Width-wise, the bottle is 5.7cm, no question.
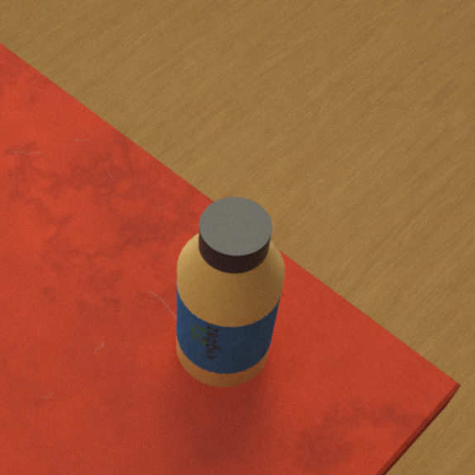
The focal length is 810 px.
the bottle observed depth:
42.5cm
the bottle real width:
5.7cm
